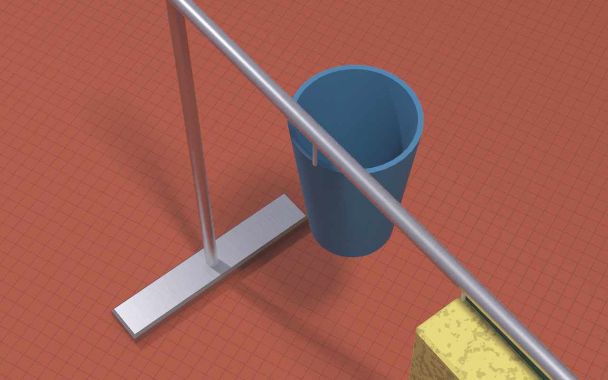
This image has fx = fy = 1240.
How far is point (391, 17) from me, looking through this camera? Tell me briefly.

105.7 centimeters from the camera.

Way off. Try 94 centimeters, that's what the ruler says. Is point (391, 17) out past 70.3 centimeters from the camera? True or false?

true

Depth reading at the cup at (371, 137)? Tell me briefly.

The depth is 63.5 centimeters.

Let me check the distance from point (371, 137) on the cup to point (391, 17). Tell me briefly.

32.3 centimeters

